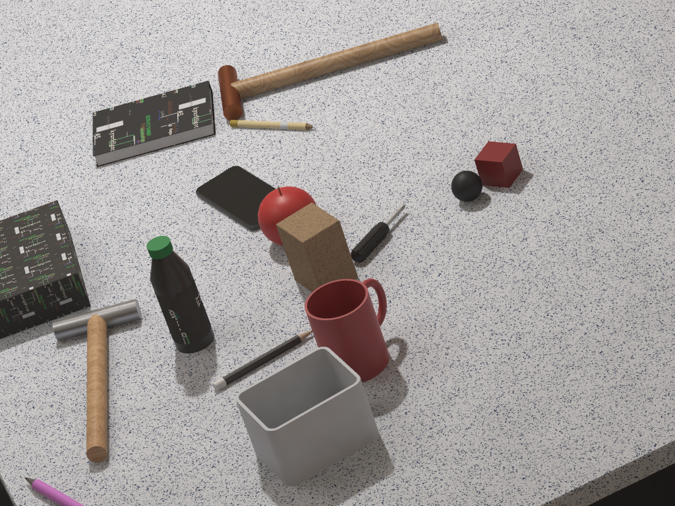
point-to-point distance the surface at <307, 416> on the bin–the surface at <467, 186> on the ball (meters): 0.5
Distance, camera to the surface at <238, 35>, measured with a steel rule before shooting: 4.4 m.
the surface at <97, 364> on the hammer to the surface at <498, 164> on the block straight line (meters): 0.61
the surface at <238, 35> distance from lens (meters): 4.4
